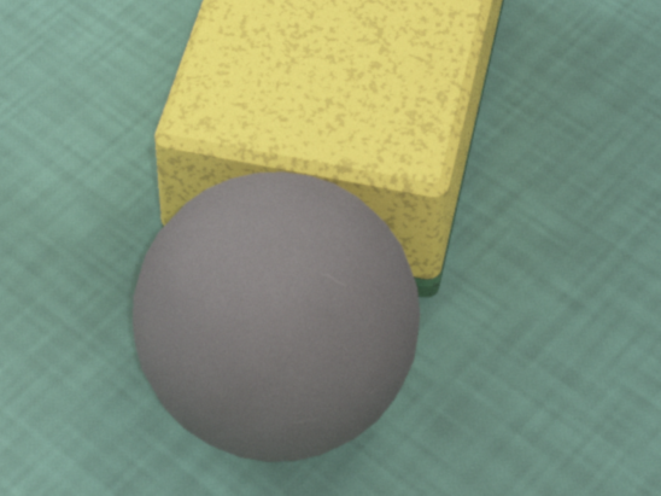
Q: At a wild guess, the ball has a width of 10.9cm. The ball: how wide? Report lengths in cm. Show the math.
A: Distance from the camera ≈ 39.5 cm
Edge pixels: (133, 317), (419, 317)
Size in pixels = 419 - 133 = 286 px
Focal length ≈ 2050 px
Physical size = distance from the camera · size in pixels / focal length = 39.5 · 286 / 2050 = 5.5 cm
